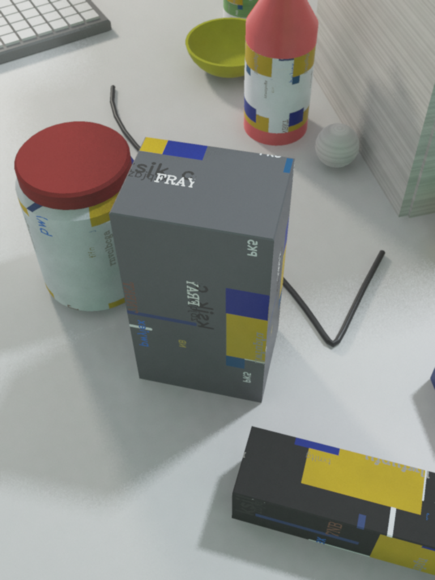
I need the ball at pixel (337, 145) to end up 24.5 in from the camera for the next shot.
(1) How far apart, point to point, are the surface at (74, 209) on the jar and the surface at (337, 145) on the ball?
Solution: 10.5 in
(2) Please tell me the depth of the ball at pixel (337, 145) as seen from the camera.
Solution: 24.3 in
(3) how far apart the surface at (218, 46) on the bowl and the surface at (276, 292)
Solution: 16.7 in
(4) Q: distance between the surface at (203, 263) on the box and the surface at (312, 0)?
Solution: 22.6 in
